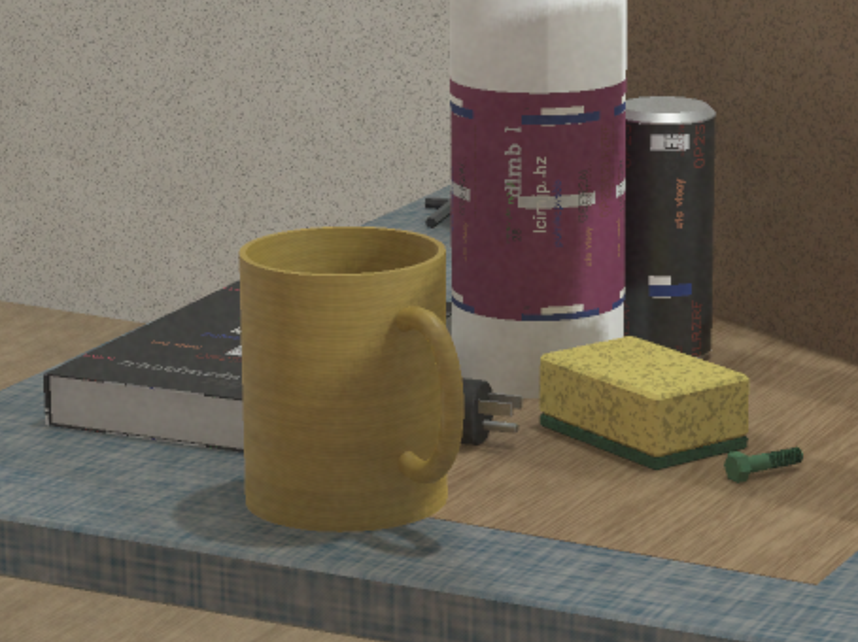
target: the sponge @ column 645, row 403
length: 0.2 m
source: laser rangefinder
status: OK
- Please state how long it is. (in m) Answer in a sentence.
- It's 0.2 m long.
